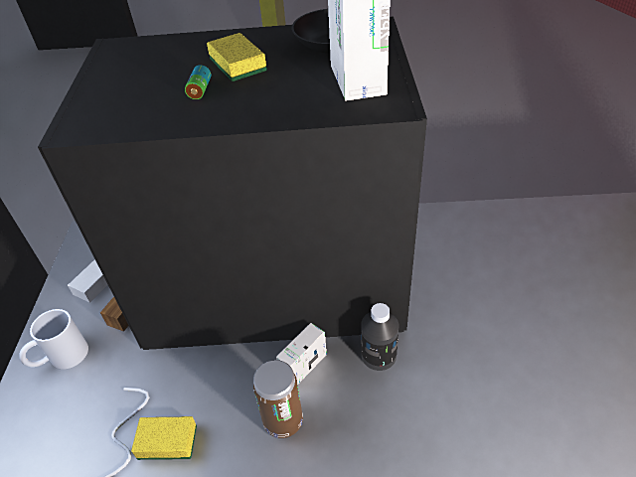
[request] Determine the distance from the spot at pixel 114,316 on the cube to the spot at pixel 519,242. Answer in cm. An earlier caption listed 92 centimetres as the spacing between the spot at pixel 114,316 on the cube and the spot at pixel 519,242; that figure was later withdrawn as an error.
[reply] Measured in 3D, the distance from the spot at pixel 114,316 on the cube to the spot at pixel 519,242 is 83 centimetres.
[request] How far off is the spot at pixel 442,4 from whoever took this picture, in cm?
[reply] Seen from the camera, the spot at pixel 442,4 lies at a depth of 347 centimetres.
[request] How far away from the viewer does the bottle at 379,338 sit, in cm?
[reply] The z-distance from the camera to the bottle at 379,338 is 90 centimetres.
